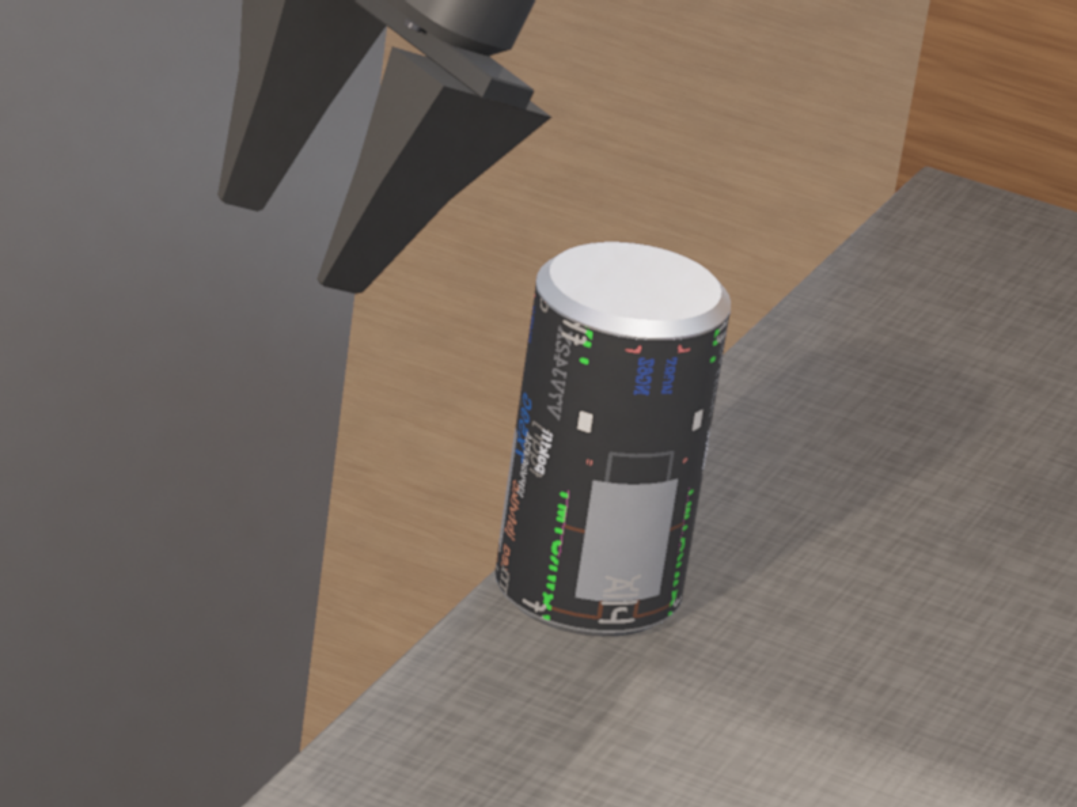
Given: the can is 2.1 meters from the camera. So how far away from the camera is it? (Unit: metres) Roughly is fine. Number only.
2.1

